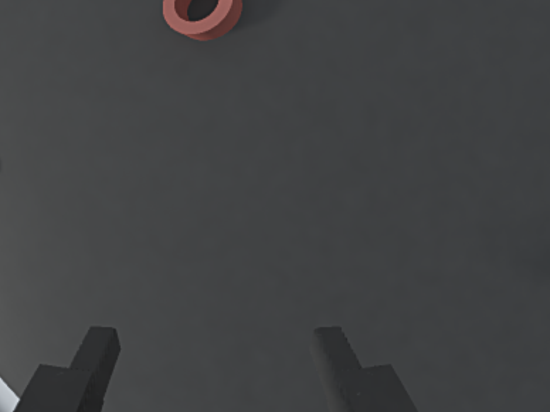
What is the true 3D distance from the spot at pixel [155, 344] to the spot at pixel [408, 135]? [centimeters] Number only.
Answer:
30.6
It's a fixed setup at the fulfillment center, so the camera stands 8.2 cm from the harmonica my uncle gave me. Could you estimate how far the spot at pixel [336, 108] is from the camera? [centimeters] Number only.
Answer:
18.7
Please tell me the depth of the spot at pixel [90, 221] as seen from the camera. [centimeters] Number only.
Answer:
25.2
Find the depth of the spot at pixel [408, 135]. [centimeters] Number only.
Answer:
18.1
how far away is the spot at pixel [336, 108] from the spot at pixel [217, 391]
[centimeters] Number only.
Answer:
29.7
